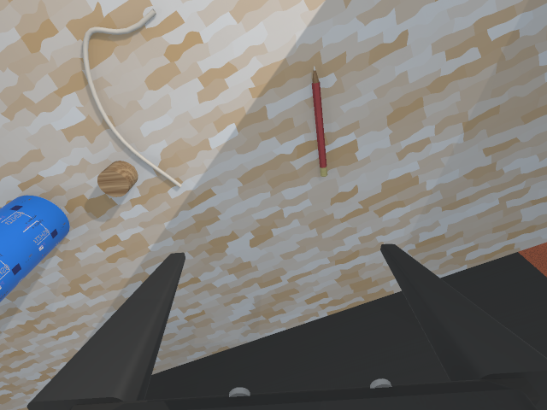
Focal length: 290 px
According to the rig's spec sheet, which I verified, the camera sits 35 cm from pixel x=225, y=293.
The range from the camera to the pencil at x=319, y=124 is 24 cm.
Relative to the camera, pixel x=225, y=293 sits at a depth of 35 cm.
